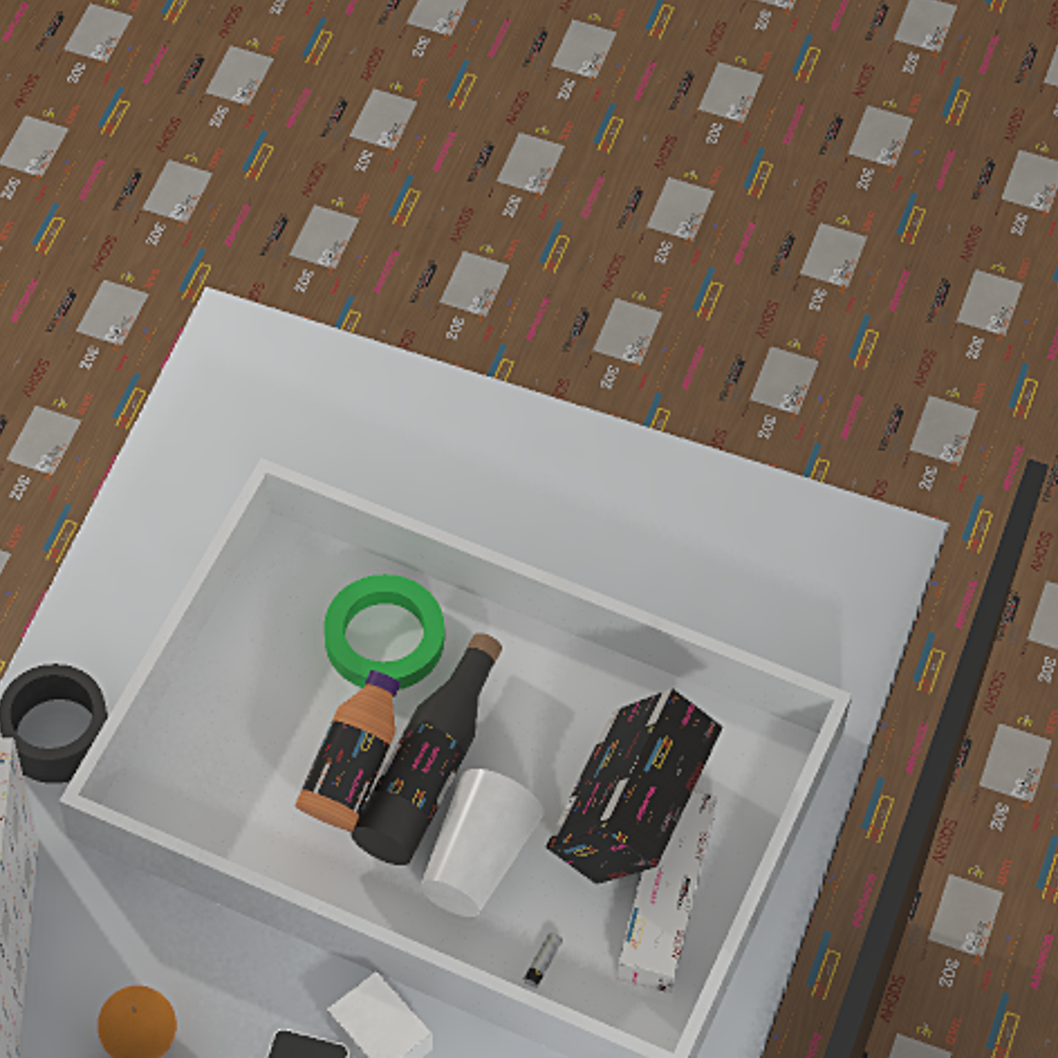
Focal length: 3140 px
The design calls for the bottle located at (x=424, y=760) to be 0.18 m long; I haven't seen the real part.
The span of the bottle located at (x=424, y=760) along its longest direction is 0.24 m.
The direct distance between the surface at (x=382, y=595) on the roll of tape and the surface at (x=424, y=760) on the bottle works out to 0.21 m.
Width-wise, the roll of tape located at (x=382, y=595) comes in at 0.11 m.
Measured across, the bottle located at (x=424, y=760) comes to 0.06 m.
